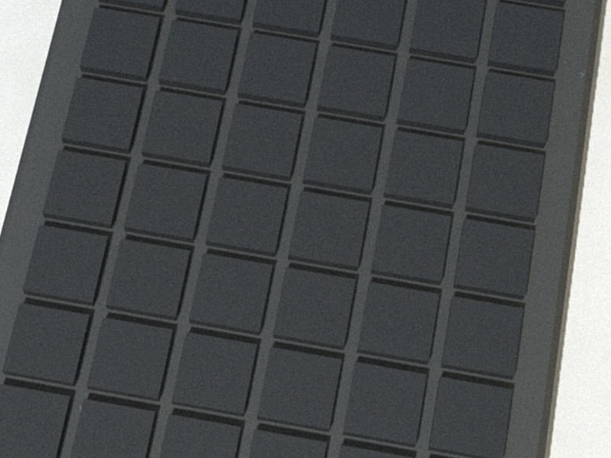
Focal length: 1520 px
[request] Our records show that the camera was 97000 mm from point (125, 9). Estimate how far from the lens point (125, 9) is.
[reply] Roughly 368 mm. The 97000 mm figure must have the wrong number or unit.
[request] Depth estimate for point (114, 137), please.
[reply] About 353 mm.
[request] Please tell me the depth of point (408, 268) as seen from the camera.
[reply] About 343 mm.
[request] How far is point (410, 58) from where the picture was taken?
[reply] About 365 mm.
